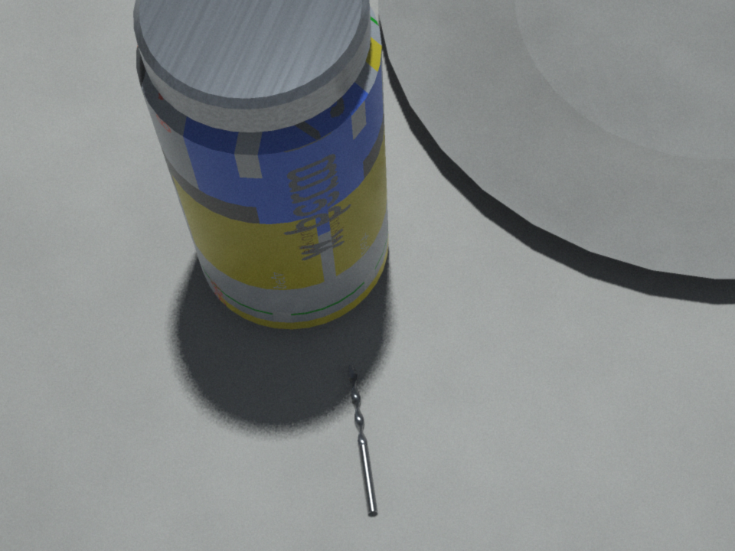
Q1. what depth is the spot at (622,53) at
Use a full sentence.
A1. The range from the camera to the spot at (622,53) is 0.498 m.

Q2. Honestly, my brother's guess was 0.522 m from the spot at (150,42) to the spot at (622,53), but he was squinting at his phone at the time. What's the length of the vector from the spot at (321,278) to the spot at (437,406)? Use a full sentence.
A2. From the spot at (321,278) to the spot at (437,406) it is 0.063 m.

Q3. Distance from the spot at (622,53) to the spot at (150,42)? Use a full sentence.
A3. The 3D distance between the spot at (150,42) and the spot at (622,53) comes to 0.224 m.

